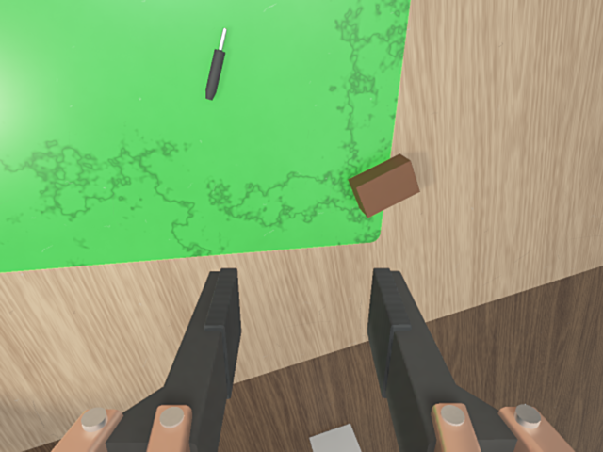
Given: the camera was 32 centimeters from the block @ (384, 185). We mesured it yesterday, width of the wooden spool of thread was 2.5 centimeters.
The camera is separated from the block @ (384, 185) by 32 centimeters.
